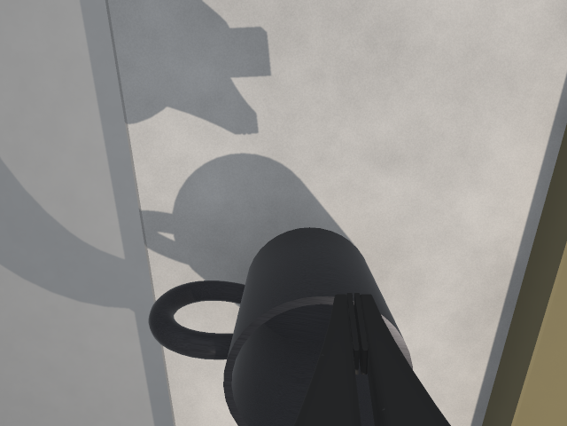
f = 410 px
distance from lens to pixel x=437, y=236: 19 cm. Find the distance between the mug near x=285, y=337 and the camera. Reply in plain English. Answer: The camera is 20.1 cm from the mug near x=285, y=337.
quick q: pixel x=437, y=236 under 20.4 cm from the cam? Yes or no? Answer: Yes
